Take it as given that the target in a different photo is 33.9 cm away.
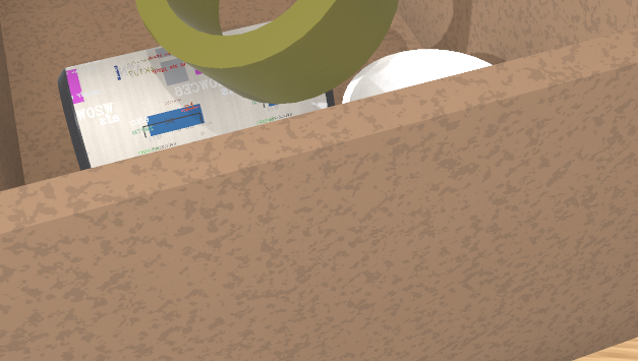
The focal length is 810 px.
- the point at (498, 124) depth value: 21.2 cm
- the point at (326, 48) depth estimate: 31.4 cm
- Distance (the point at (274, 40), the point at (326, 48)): 2.2 cm
